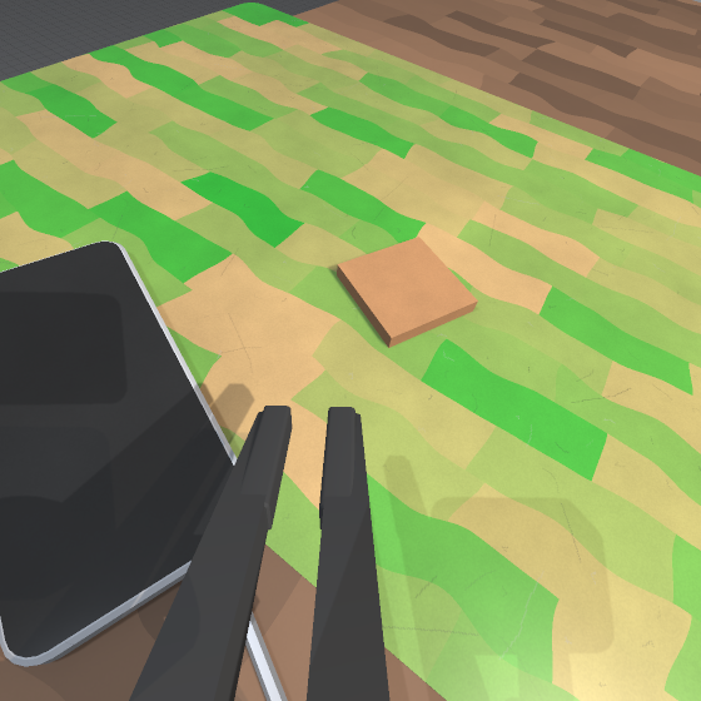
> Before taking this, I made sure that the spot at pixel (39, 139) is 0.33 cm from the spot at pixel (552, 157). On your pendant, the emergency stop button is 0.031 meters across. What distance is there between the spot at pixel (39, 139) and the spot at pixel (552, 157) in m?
I think there's been a mix-up: it looks like 0.33 meters, not 0.33 cm.
